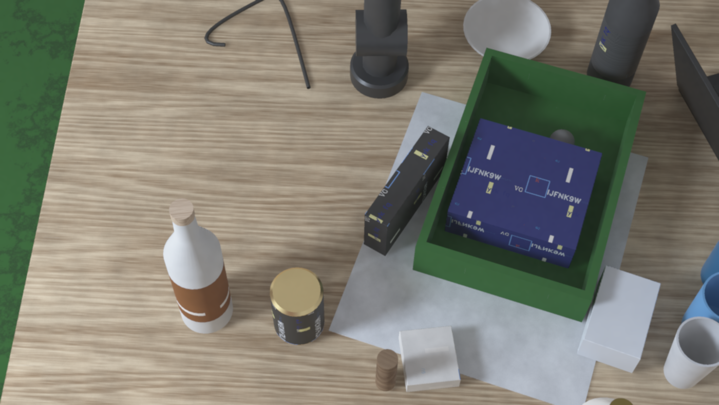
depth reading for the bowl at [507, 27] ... 6.3 feet
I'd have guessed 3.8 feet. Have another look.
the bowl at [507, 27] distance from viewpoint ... 6.3 feet
